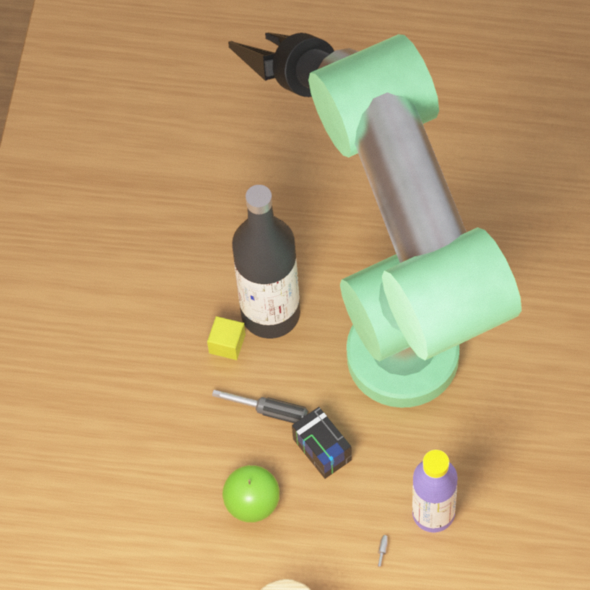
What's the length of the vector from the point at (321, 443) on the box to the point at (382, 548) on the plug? 0.15 meters
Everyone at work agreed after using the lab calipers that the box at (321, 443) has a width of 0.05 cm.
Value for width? I think there's been a mix-up: it looks like 0.05 meters, not 0.05 cm.
